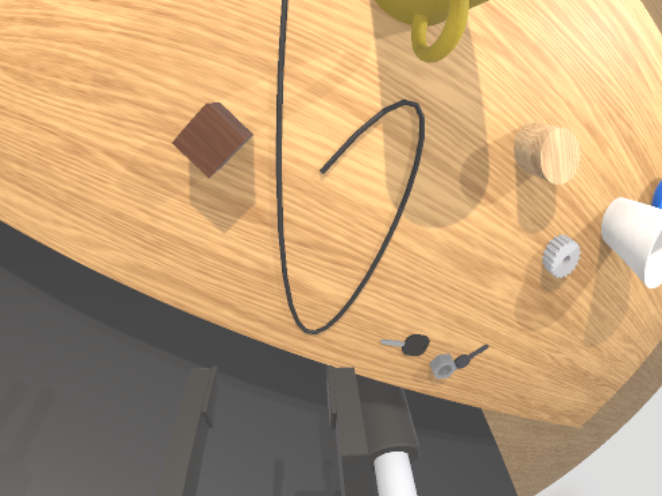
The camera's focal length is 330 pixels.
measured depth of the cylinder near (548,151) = 20.7 cm.
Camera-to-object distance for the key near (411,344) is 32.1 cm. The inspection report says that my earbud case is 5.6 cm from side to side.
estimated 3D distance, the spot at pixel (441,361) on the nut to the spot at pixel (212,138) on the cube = 30.5 cm.
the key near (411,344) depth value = 32.1 cm.
